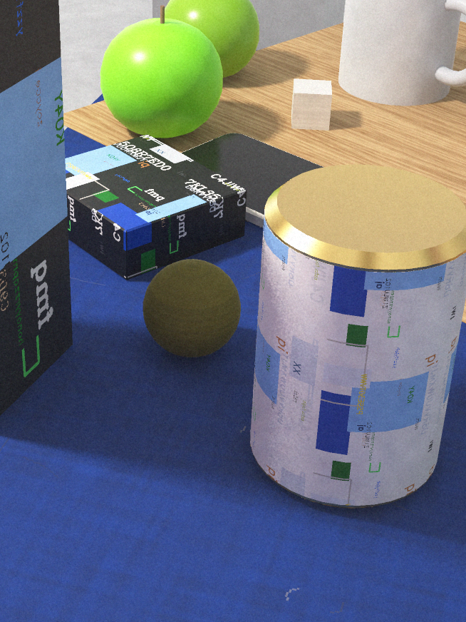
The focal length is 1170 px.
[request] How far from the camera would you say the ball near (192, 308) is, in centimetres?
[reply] 49.2 cm
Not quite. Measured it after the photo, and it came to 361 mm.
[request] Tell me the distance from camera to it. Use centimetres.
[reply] 36.1 cm
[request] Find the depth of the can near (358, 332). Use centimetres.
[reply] 28.9 cm
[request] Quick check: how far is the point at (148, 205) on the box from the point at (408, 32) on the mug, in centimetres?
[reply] 18.9 cm
